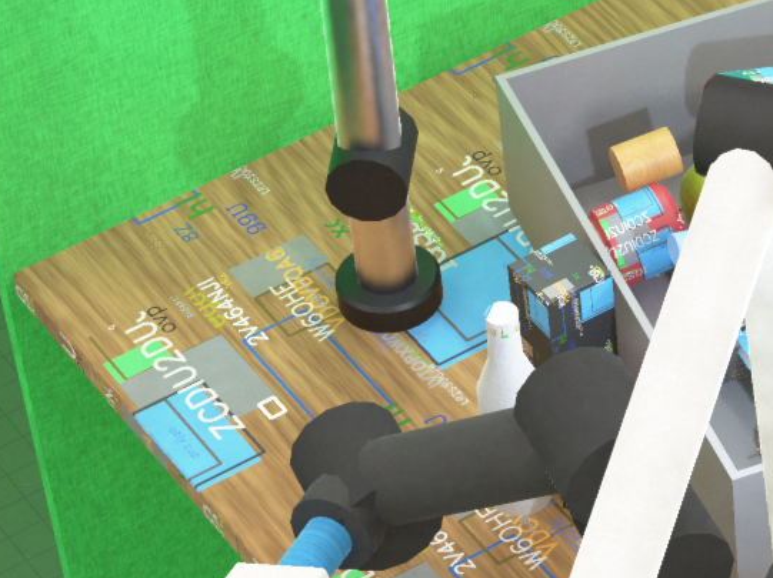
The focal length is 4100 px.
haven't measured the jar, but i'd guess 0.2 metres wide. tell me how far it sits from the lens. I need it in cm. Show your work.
True span: about 7.7 cm
Edge pixels: (608, 249), (681, 217)
Span in the image = sqrt((681 - 608)^2 + (249 - 217)^2) = 80 px
Distance = focal length * true span / span in the image = 4100 * 7.7 / 80 = 394.6 cm
